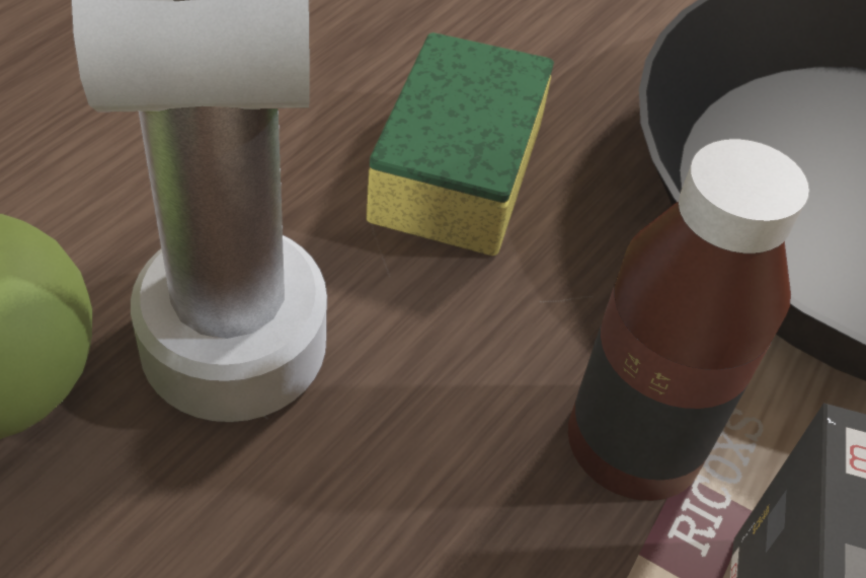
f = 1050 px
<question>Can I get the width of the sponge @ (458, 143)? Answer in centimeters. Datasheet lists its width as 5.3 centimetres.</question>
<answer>5.3 centimetres.</answer>
